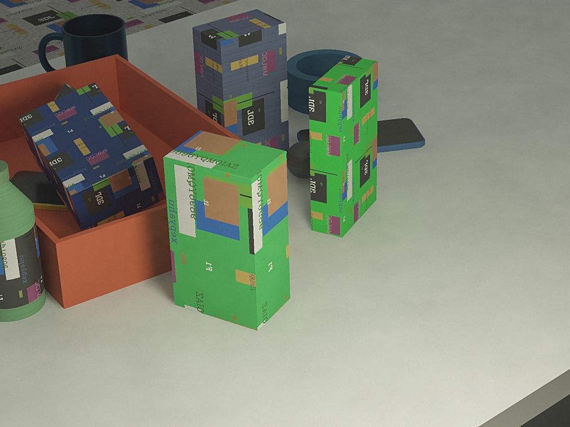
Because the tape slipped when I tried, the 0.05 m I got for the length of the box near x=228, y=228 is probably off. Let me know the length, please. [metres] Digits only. 0.18
